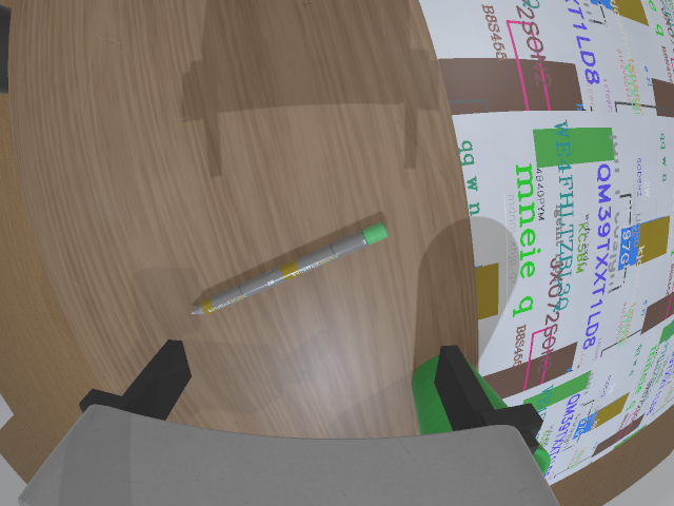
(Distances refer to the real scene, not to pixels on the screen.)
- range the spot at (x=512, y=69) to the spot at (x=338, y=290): 174mm
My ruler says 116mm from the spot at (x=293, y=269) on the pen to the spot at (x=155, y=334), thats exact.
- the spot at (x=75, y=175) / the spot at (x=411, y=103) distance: 219mm
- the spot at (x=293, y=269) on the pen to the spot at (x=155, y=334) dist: 116mm
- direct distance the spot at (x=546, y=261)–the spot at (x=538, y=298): 28mm
